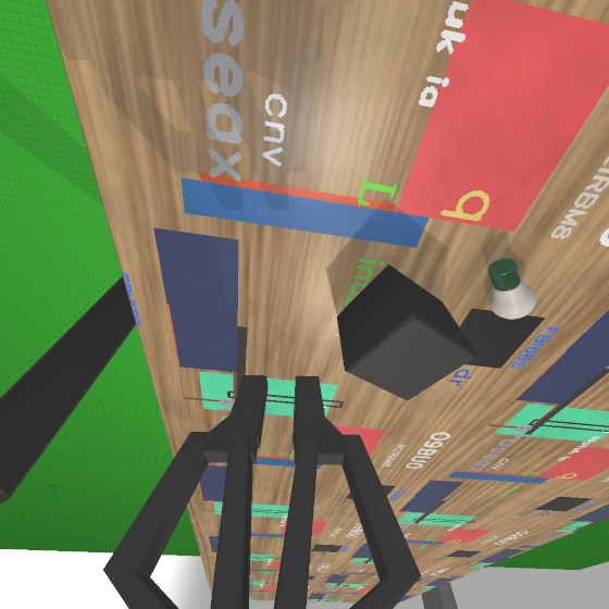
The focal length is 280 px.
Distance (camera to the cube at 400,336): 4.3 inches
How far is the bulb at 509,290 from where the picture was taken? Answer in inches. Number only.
5
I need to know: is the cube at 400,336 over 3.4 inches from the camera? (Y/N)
Y
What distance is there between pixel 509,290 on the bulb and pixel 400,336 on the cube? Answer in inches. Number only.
2.4
